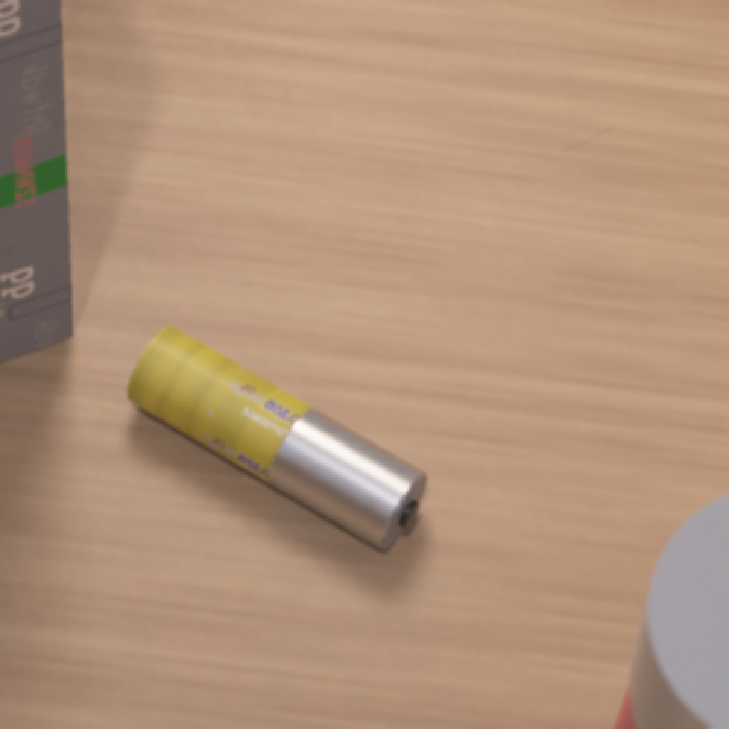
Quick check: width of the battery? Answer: 0.014 meters
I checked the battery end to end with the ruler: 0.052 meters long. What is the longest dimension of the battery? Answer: 0.052 meters
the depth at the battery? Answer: 0.633 meters
